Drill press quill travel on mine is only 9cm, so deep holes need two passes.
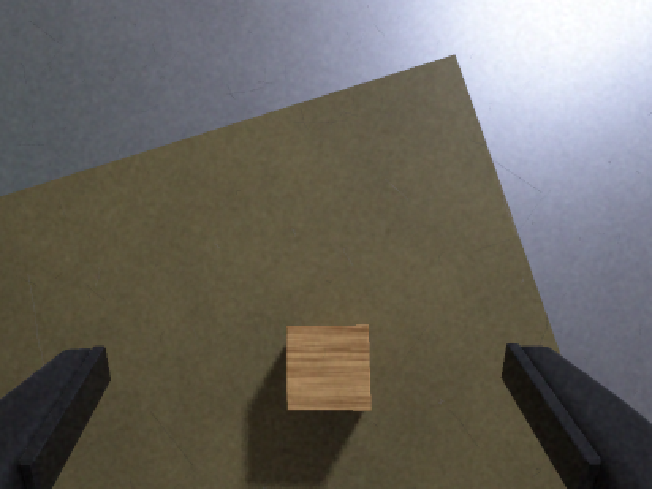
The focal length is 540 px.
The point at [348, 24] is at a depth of 25.7cm.
